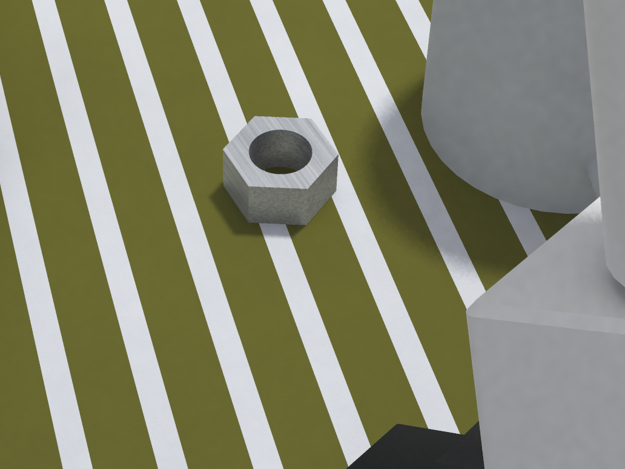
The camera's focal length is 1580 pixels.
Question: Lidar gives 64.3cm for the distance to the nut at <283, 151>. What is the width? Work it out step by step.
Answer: Distance = 64.3 cm (from the question)
Edge pixels: (222, 168), (336, 173)
Apparent span = sqrt((336 - 222)^2 + (173 - 168)^2) = 114 px
Actual span = distance * apparent span / focal length = 64.3 * 114 / 1580 = 4.6 cm
